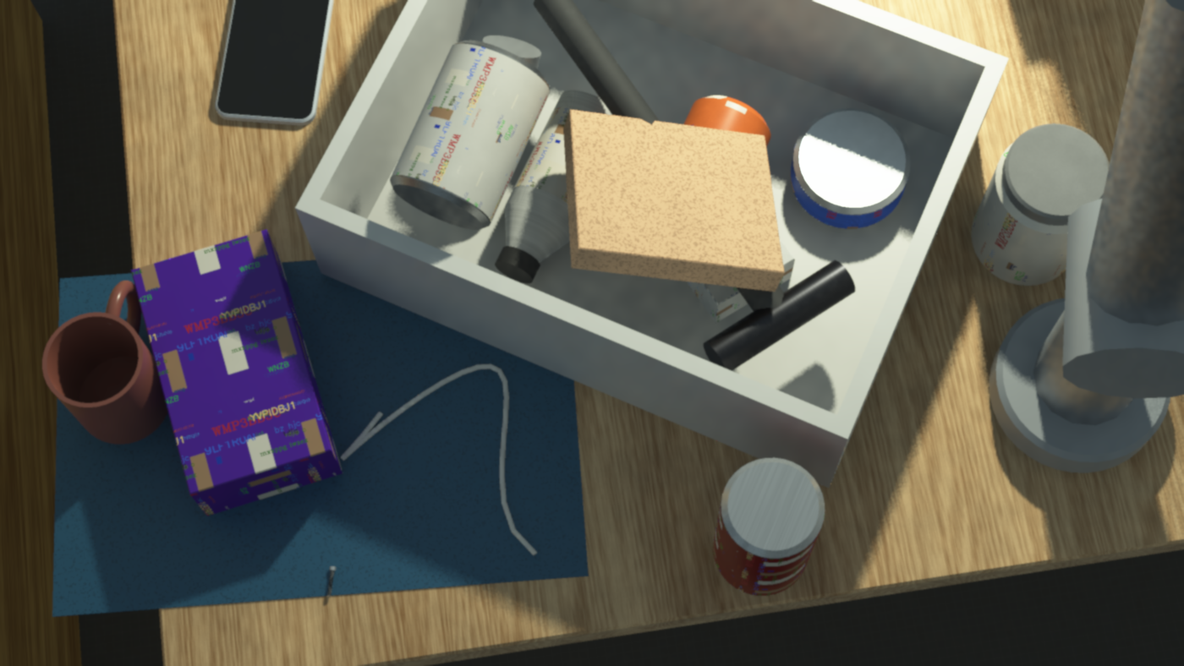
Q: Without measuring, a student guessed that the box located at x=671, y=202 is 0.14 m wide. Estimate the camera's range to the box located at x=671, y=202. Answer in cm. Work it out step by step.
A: Physical size ~ 14.6 cm
Opposite edges: (566, 188), (775, 212)
Apparent size = sqrt((775 - 566)**2 + (212 - 188)**2) = 210 px
Focal length ~ 1920 px
Distance from the camera = focal length * physical size / apparent size = 1920 * 14.6 / 210 = 133.5 cm
